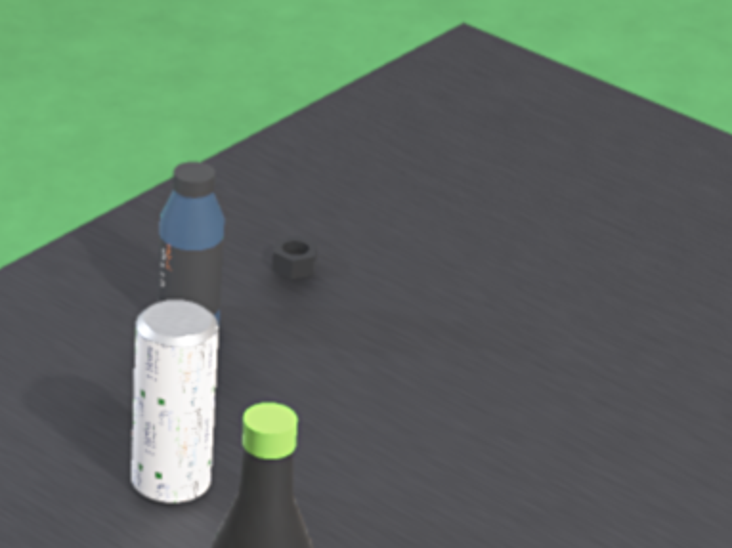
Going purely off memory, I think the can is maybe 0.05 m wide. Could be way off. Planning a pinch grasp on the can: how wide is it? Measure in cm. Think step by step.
Distance: about 197.1 cm
Edges: (134, 400), (212, 403)
Span in the image = sqrt((212 - 134)^2 + (403 - 400)^2) = 78 px
Focal length: about 2980 px
Actual span = distance * span in the image / focal length = 197.1 * 78 / 2980 = 5.2 cm
